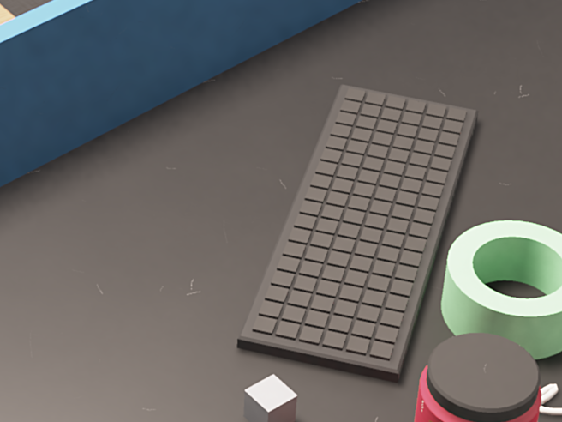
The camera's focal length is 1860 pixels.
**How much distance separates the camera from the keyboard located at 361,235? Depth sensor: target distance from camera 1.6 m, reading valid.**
1.6 m

